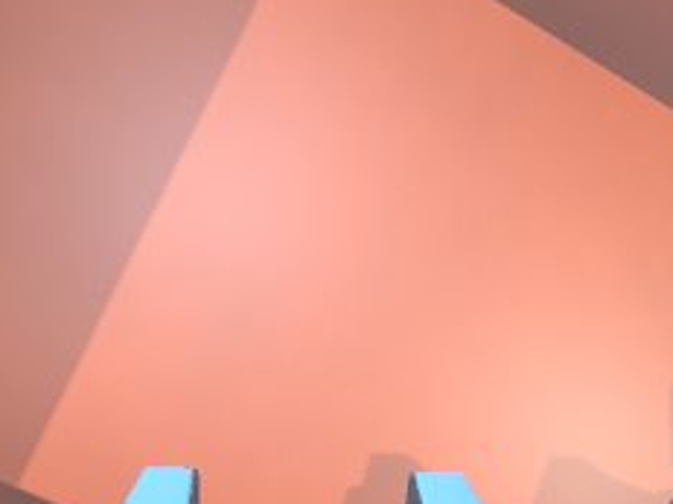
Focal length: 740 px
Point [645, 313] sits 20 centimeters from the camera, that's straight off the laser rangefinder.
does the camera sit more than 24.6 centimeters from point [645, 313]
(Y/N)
N
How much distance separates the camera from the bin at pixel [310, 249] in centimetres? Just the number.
18.2
